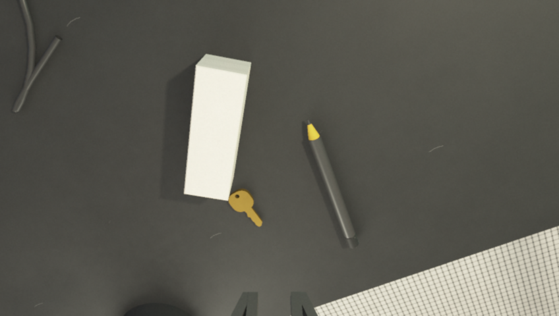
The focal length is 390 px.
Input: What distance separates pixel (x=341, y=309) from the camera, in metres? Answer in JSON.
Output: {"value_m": 1.298}
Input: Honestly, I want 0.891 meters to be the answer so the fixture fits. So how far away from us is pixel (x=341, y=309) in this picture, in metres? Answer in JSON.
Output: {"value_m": 1.298}
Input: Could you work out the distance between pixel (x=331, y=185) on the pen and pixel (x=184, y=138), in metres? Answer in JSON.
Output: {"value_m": 0.13}
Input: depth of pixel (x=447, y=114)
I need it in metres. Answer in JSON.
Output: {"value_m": 0.314}
